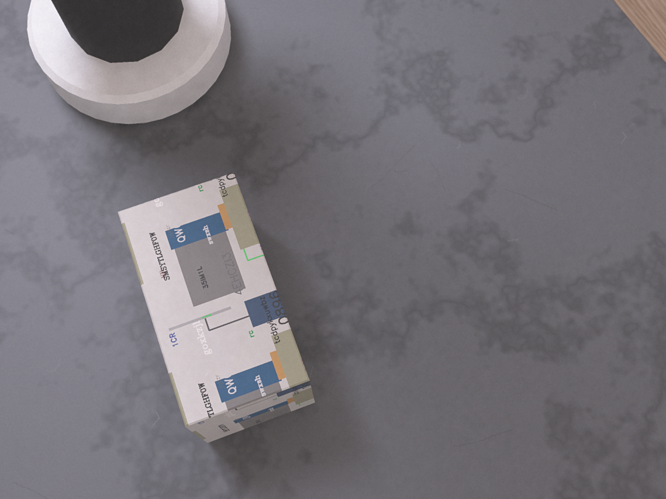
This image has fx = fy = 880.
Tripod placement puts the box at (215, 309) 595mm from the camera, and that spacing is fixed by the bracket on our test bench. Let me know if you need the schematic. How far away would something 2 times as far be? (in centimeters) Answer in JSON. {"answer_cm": 119}
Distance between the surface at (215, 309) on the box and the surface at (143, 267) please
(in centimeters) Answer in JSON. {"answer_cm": 5.8}
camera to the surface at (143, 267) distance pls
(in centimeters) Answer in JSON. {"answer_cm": 60.5}
